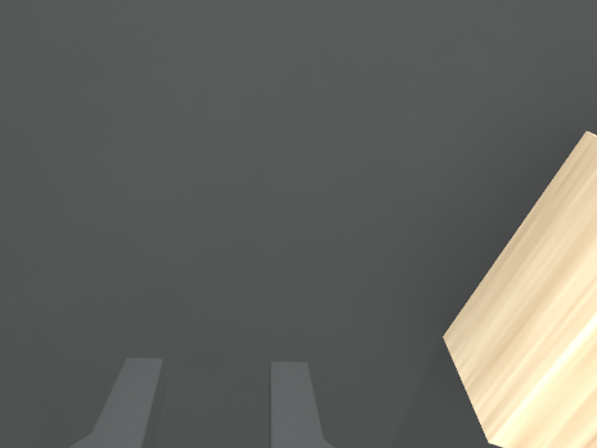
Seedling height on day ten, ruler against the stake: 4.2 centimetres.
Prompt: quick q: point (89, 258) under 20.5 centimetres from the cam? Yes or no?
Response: Yes

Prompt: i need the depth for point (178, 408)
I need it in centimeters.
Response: 20.8

